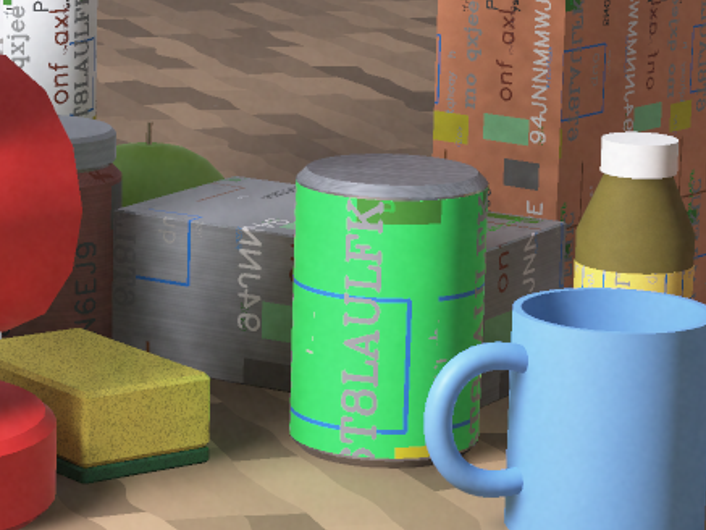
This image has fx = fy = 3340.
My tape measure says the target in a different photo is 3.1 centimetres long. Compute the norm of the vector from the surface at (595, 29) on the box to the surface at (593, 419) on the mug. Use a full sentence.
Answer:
A string stretched from the surface at (595, 29) on the box to the surface at (593, 419) on the mug would measure 32 centimetres.
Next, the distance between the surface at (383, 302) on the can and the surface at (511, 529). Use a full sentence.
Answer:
The vector from the surface at (383, 302) on the can to the surface at (511, 529) has a length of 11 centimetres.
